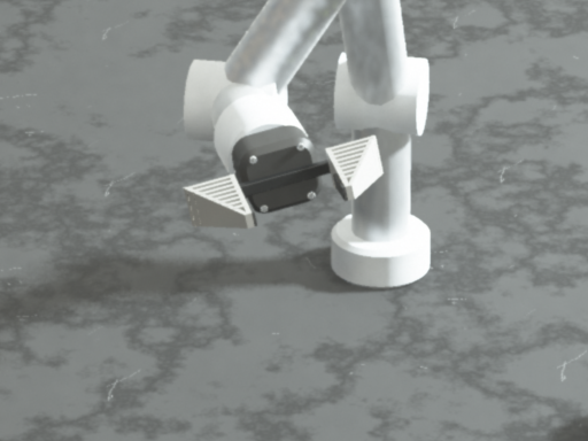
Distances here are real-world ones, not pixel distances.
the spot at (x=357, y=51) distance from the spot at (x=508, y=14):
0.65 meters.
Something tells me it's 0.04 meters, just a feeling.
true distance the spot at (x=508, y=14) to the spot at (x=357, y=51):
0.65 meters.
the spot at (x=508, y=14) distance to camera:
2.69 meters.
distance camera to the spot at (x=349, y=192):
1.83 meters.
